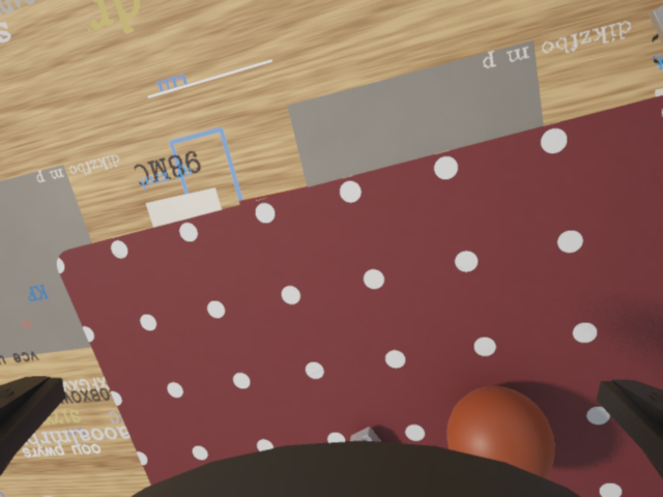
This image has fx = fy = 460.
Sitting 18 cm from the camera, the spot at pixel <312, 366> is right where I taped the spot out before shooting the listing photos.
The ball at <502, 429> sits 14 cm from the camera.
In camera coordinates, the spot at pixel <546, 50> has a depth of 13 cm.
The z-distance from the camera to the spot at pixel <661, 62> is 13 cm.
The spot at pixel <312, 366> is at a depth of 18 cm.
